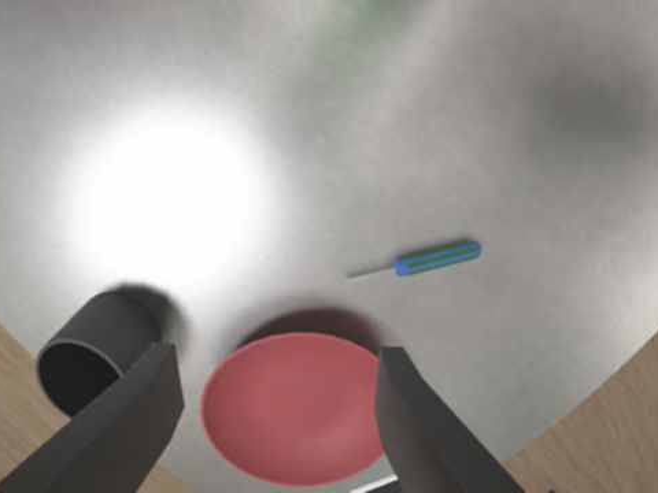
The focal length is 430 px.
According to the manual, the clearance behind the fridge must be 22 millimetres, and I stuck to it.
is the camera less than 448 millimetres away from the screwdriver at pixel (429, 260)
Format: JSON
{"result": true}
